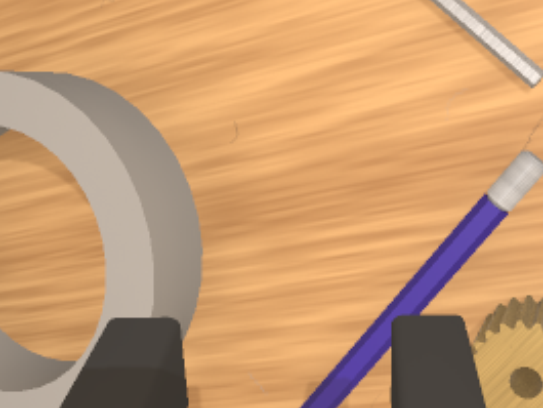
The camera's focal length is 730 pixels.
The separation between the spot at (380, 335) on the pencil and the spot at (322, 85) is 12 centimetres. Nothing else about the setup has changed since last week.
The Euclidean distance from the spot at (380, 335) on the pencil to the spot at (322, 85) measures 12 centimetres.
